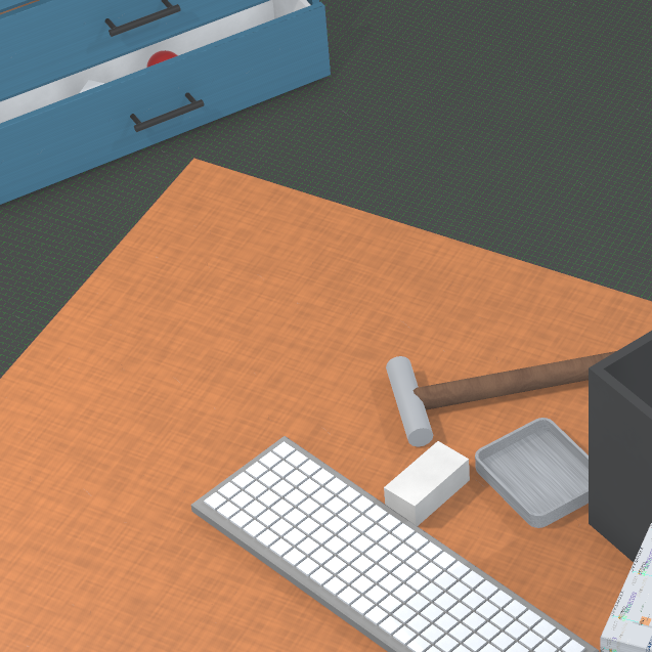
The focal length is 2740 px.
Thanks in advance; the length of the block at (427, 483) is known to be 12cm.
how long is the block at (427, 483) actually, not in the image 12cm
